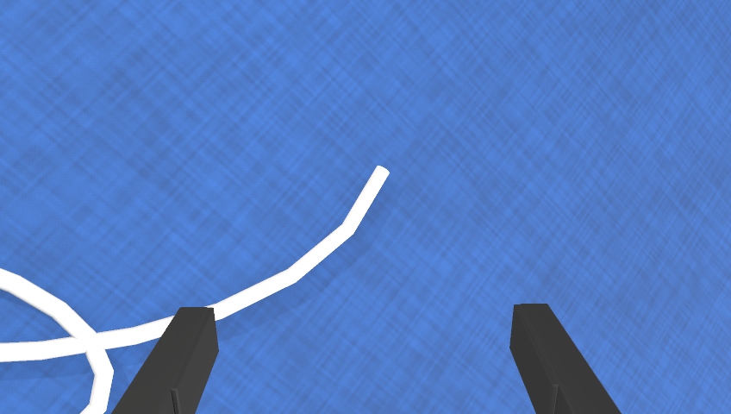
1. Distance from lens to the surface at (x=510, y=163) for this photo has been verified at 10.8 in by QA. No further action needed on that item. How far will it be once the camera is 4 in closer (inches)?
6.8 in.
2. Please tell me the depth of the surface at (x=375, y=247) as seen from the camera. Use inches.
~9.7 in.
